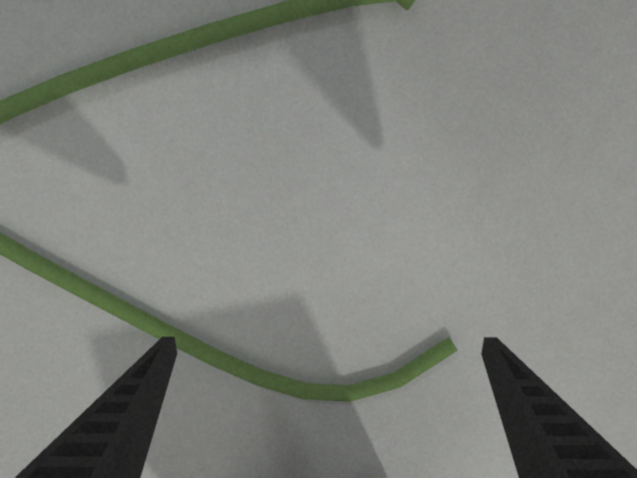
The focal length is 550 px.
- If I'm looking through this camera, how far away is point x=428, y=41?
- 6.8 inches
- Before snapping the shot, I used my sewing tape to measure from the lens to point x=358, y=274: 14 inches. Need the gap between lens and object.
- 14 inches
